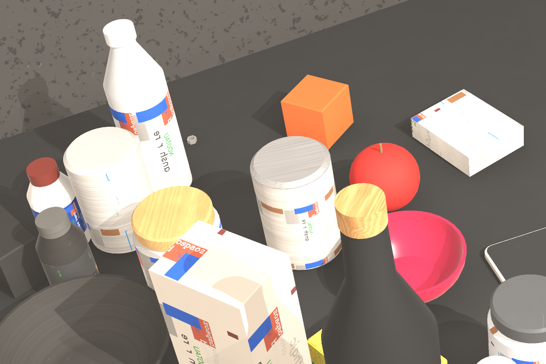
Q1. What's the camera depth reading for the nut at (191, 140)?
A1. 1205 mm

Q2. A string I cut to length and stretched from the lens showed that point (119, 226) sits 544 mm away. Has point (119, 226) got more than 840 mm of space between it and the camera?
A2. nope

